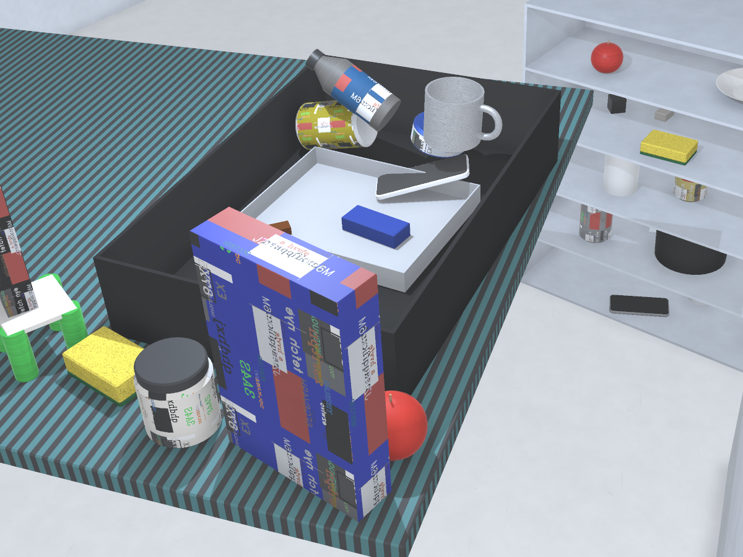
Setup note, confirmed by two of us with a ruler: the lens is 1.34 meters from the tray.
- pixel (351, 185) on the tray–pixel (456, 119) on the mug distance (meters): 0.17
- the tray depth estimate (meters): 1.34
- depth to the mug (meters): 1.24
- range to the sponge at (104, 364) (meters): 1.05
